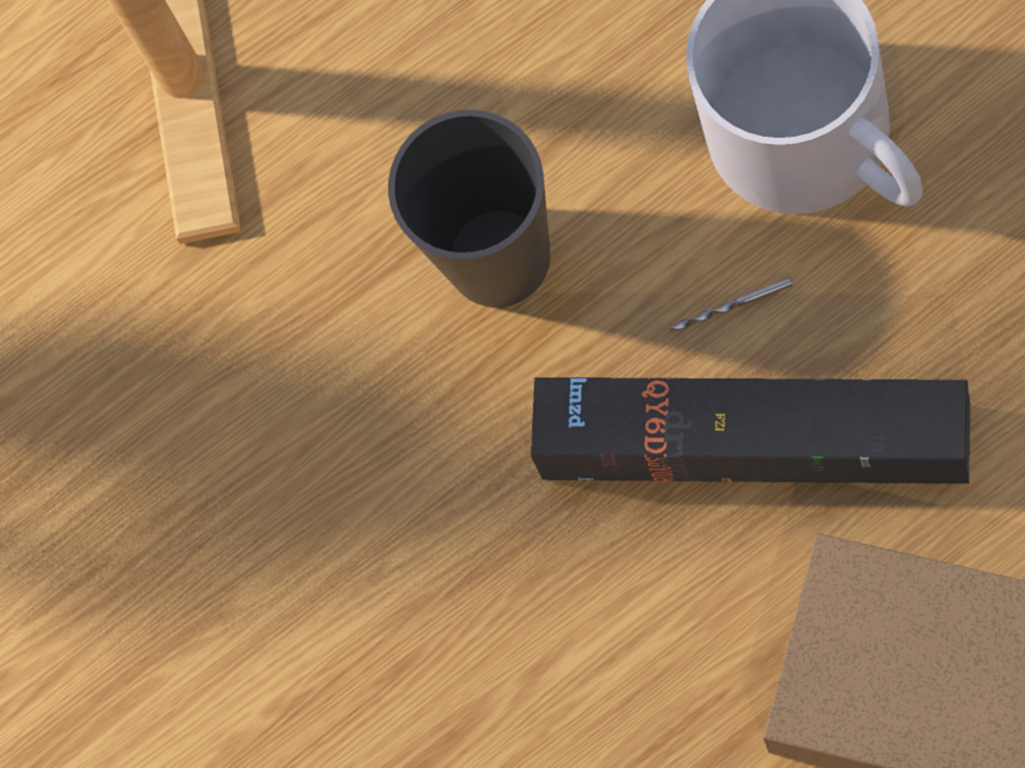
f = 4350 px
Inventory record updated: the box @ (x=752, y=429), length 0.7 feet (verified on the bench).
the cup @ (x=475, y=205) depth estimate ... 7.2 feet
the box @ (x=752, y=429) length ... 0.7 feet
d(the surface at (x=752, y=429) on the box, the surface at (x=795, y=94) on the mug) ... 0.6 feet
